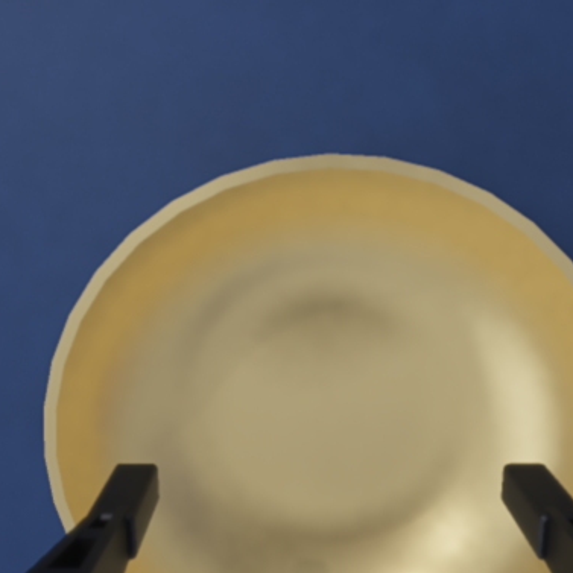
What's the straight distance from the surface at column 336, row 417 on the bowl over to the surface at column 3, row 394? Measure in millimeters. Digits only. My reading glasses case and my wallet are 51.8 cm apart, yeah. 109
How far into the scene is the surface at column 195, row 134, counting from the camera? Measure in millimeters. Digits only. 149
